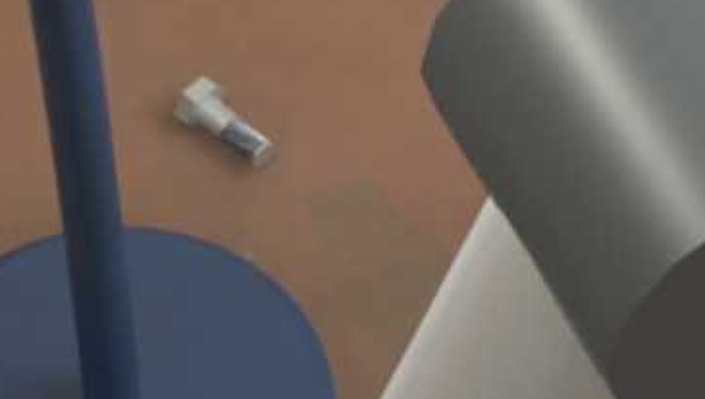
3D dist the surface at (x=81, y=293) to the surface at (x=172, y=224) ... 0.1 metres
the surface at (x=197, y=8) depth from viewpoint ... 1.4 metres
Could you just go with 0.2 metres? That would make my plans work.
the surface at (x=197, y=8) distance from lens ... 1.4 metres
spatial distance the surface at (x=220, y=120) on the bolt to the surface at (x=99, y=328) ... 0.1 metres
